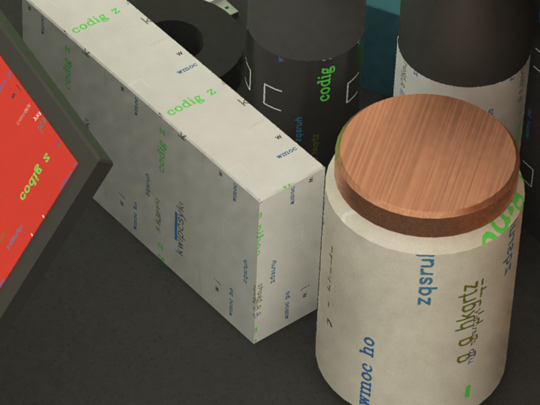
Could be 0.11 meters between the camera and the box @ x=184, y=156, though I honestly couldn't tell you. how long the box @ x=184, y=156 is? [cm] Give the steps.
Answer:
Depth ≈ 156.4 cm
Endpoints: (22, 13), (318, 281)
Size in the image = sqrt((318 - 22)^2 + (281 - 13)^2) = 399 px
Focal length ≈ 3370 px
Real size = depth * size in the image / focal length = 156.4 * 399 / 3370 = 18.5 cm
